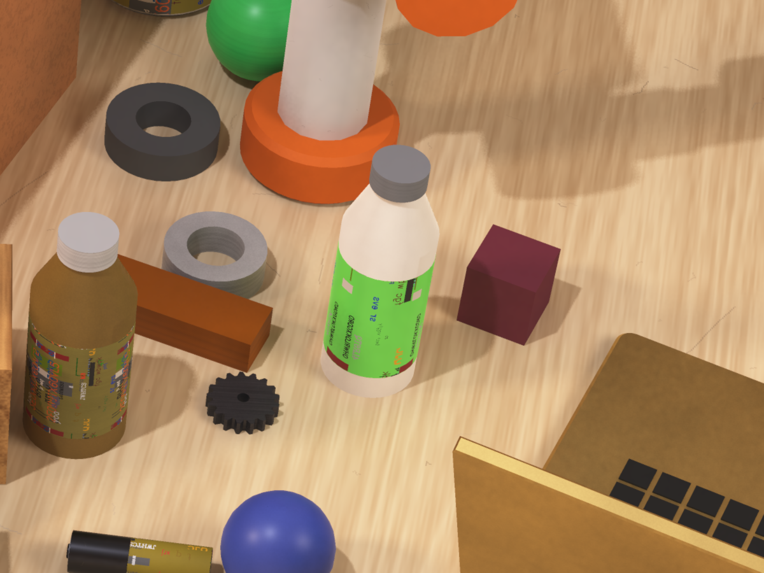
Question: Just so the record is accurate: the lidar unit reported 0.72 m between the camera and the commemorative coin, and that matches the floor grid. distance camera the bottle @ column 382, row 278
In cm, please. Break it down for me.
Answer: Real size: about 5.1 cm
Endpoints: (335, 263), (431, 279)
Apparent size = sqrt((431 - 335)^2 + (279 - 263)^2) = 97 px
Focal length: about 2920 px
Depth = focal length * real size / apparent size = 2920 * 5.1 / 97 = 153.5 cm
